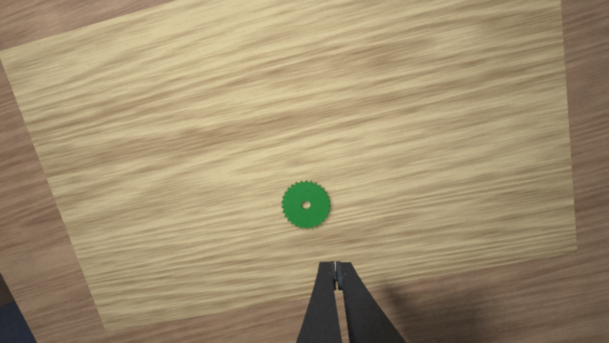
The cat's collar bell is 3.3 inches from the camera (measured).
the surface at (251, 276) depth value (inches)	13.5
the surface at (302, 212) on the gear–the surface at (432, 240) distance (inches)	6.2
